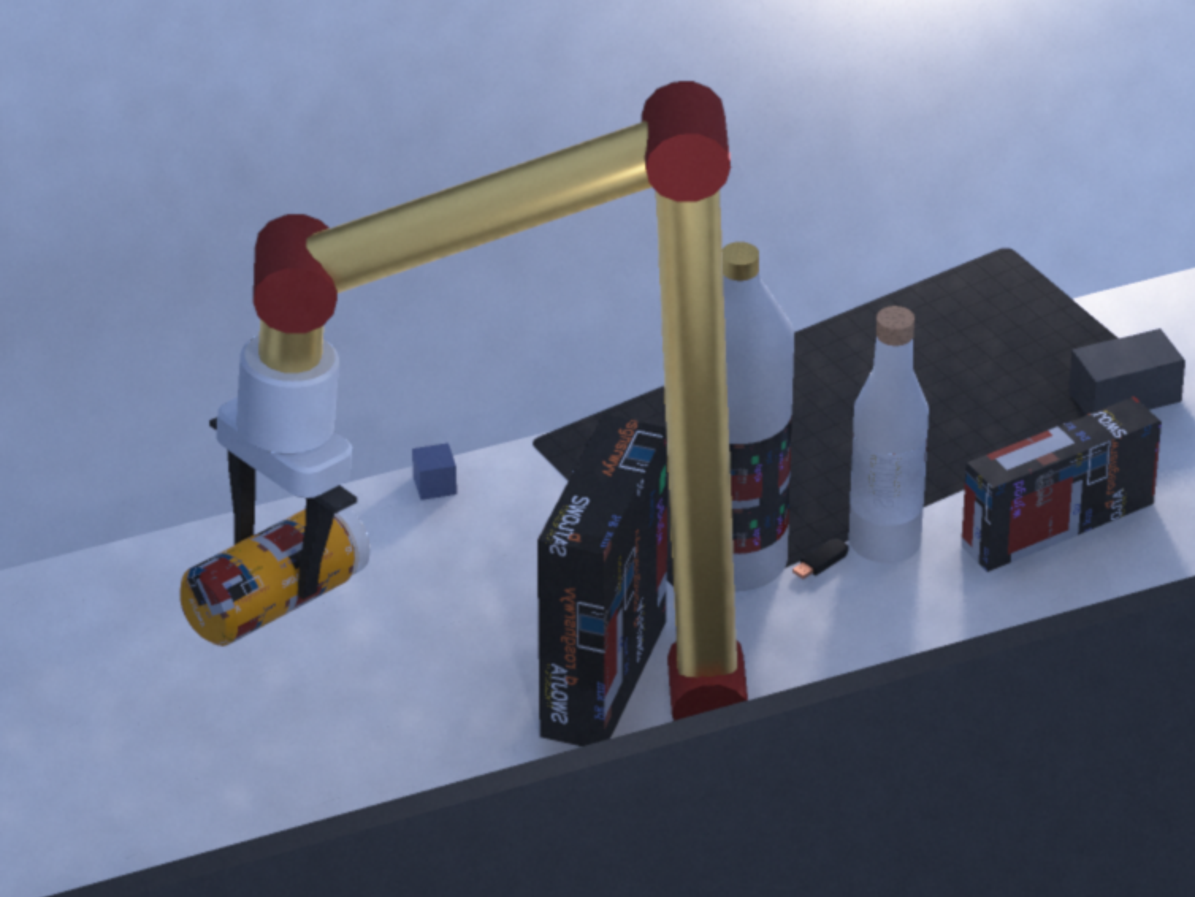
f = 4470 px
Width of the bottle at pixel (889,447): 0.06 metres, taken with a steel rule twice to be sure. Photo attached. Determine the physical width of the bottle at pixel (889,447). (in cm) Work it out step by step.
True size ≈ 6.0 cm, as given
Answer: 6.0 cm
